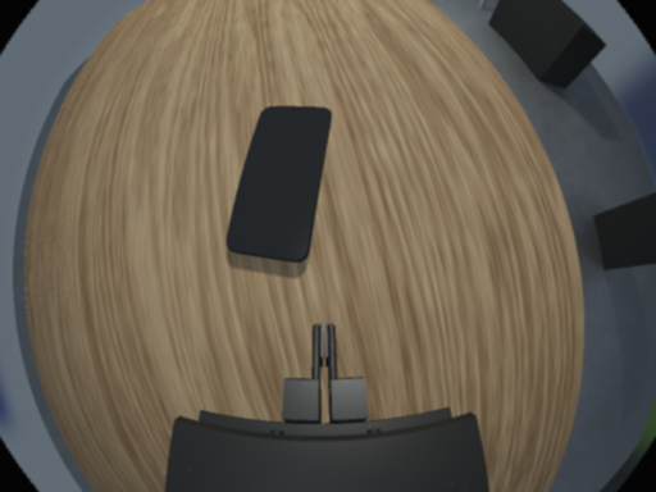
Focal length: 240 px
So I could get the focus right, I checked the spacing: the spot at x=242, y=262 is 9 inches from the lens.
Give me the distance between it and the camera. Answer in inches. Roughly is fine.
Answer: 9 inches
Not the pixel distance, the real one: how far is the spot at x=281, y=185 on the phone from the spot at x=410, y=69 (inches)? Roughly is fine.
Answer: 10 inches
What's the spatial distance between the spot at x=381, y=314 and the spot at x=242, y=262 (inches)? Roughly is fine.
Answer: 6 inches
